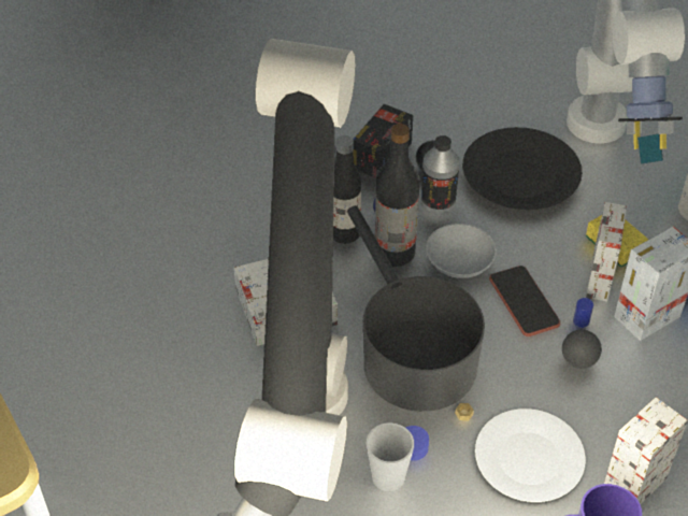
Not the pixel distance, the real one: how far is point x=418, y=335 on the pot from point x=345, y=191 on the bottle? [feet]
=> approximately 0.9 ft
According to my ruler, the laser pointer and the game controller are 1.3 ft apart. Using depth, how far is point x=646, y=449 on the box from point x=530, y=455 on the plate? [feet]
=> approximately 0.8 ft
